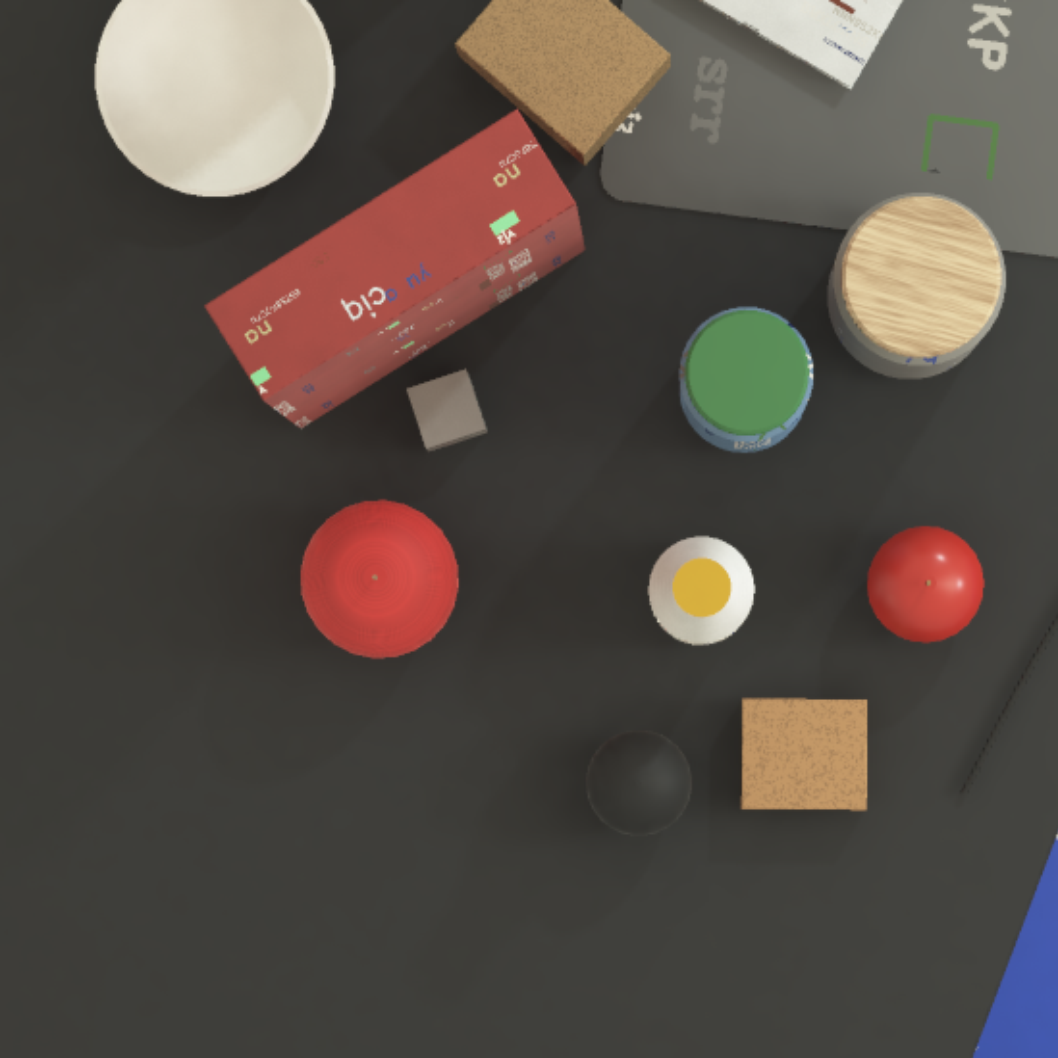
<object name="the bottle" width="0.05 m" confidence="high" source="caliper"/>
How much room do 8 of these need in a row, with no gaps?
0.4 m
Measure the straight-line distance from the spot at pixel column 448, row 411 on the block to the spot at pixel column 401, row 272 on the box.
About 0.22 m
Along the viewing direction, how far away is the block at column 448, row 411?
About 2.68 m
